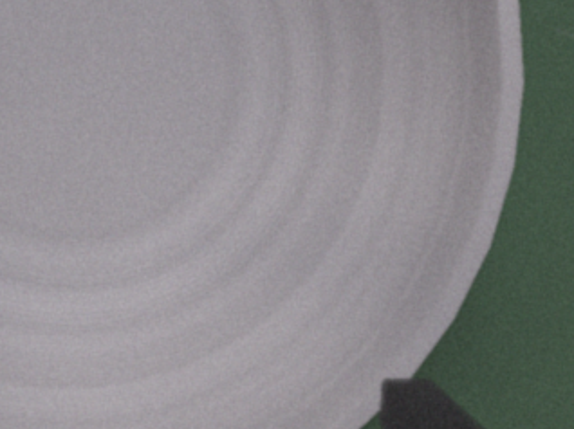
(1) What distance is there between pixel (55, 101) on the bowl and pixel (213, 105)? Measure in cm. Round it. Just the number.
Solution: 3
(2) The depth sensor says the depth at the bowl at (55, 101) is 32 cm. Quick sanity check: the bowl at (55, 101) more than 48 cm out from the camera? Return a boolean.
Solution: false
